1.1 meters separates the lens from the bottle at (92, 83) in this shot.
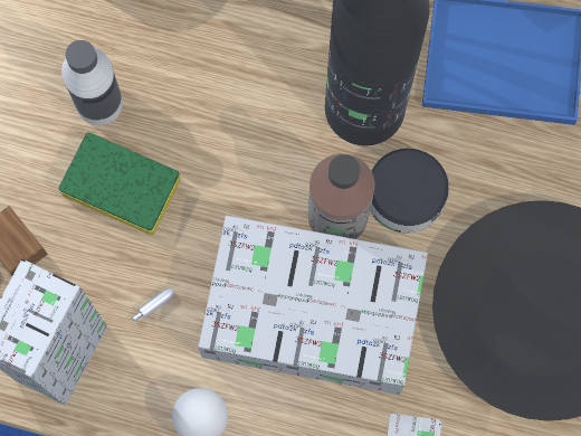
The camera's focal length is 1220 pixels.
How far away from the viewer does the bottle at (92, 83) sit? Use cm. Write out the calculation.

Depth = 110.0 cm, as given
There's nothing to calculate: the depth is 110.0 cm.
